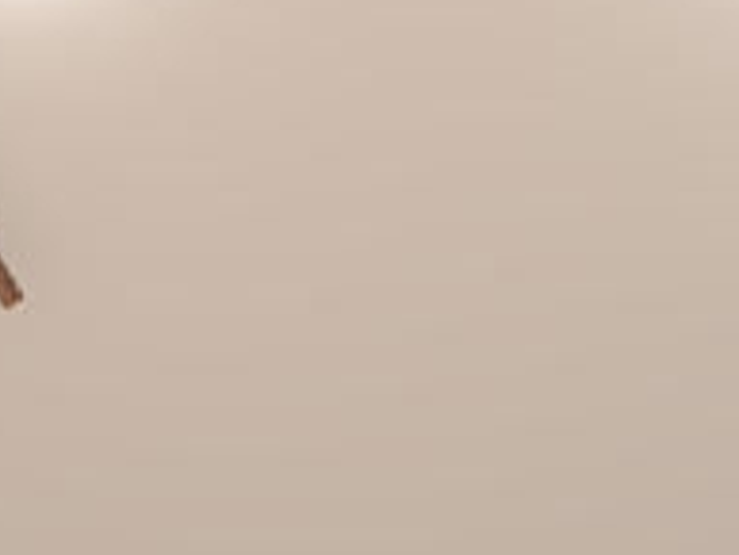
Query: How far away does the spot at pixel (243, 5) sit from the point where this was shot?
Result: 22.4 centimetres
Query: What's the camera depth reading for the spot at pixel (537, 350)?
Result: 27.3 centimetres
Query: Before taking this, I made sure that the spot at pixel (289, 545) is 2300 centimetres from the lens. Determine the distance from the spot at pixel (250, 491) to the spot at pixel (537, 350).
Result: 6.8 centimetres
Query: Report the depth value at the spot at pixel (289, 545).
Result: About 28.1 centimetres, going by the photo. Is 2300 centimetres a typo?
